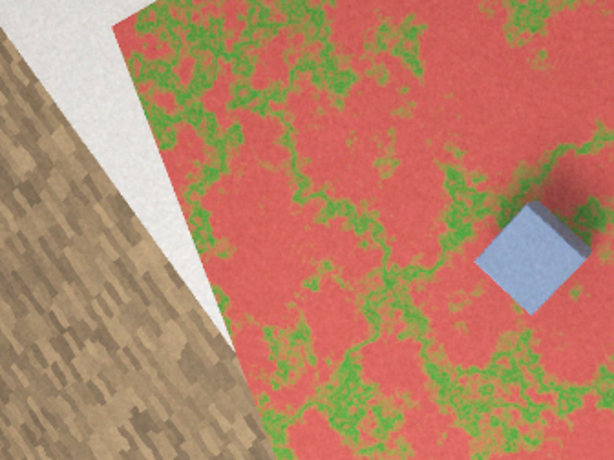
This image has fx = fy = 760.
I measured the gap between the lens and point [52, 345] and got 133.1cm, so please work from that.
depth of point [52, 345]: 133.1cm
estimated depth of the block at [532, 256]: 34.2cm
